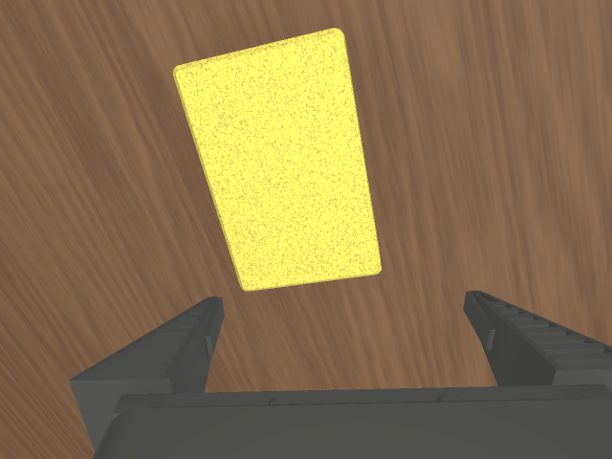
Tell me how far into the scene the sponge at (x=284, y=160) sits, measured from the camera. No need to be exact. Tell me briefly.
Close to 7 inches.
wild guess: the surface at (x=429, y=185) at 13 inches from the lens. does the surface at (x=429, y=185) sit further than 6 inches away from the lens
Yes.
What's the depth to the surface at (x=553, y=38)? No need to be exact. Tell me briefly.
It's 7 inches away.
